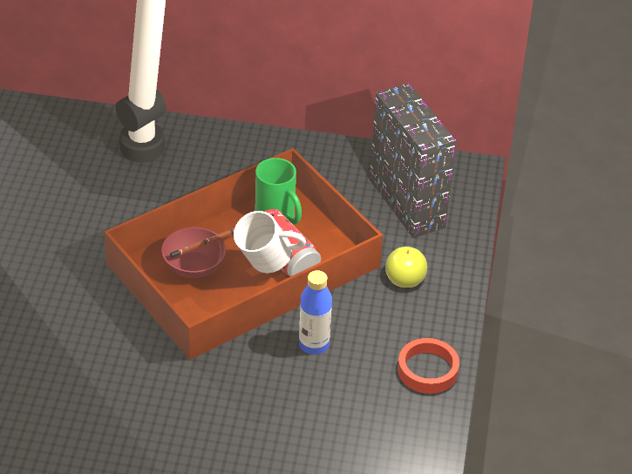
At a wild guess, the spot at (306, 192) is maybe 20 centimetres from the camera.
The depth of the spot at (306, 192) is 307 centimetres.
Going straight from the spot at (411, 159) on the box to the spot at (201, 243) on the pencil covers 38 centimetres.
